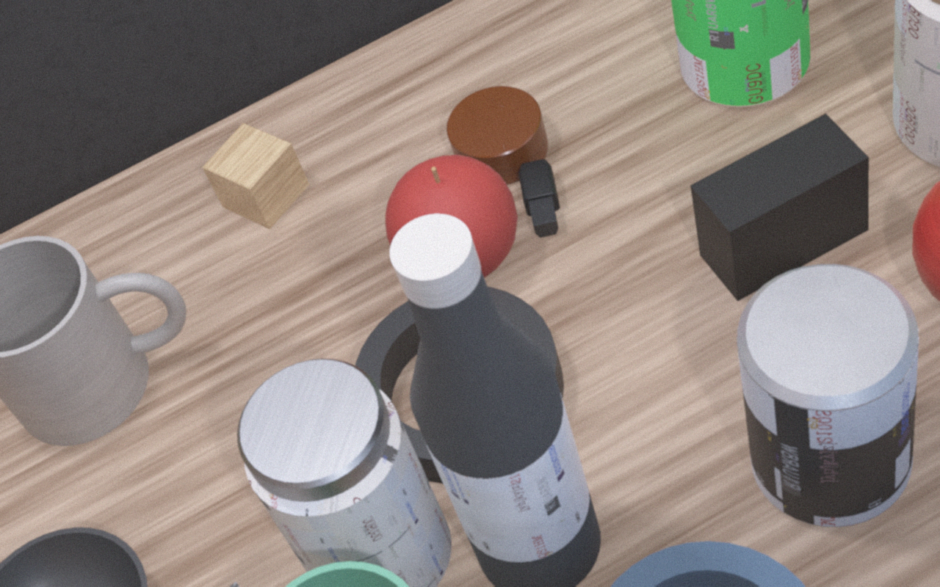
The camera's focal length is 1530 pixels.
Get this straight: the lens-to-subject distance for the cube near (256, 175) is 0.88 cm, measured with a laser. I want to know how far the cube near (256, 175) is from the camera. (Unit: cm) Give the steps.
0.88 cm can't be right, so I'll go by the picture.
Actual size ≈ 5.2 cm
Endpoints: (222, 145), (291, 205)
Size in pixels = √((291 - 222)² + (205 - 145)²) = 91 px
Depth = focal length · actual size / size in pixels = 1530 · 5.2 / 91 = 87.4 cm
